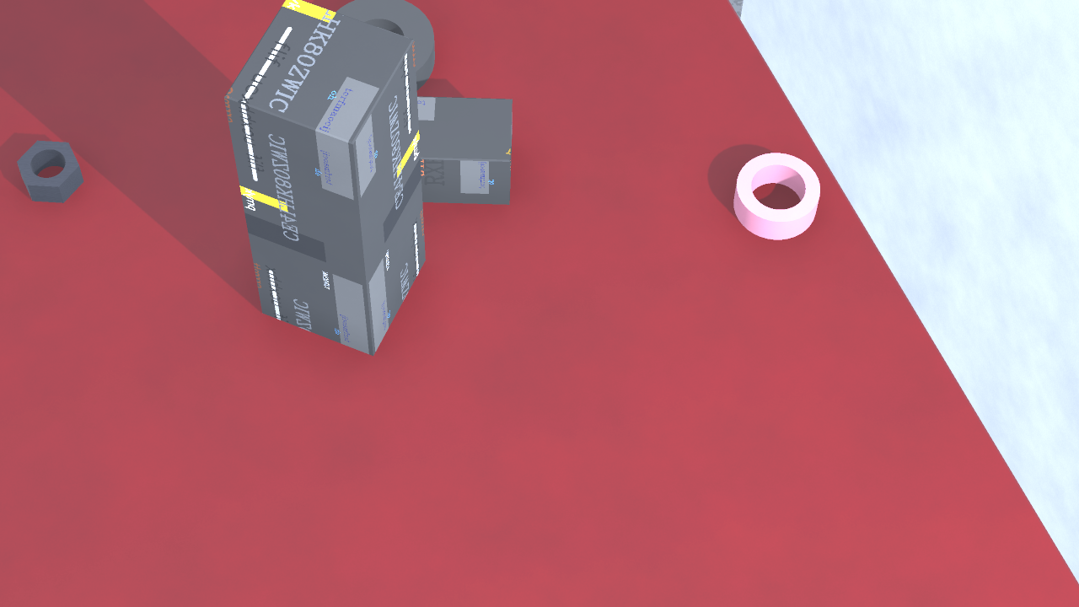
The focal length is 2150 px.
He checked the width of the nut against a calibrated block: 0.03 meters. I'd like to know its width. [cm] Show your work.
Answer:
Real size ≈ 3.0 cm (given)
There's nothing to calculate: the width is 3.0 cm.
